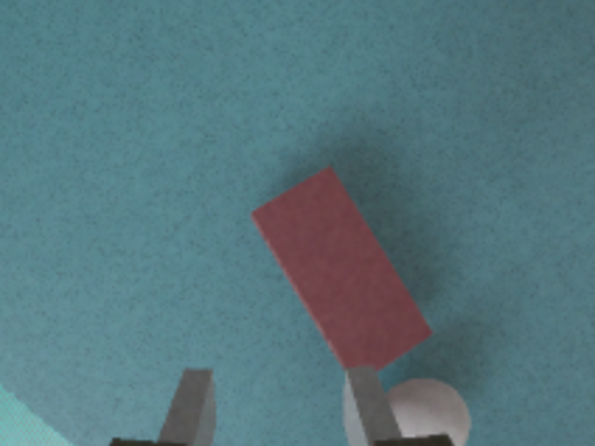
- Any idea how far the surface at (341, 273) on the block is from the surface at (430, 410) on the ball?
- 9.2 cm
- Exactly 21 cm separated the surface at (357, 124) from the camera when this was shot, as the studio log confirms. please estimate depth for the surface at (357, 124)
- 21 cm
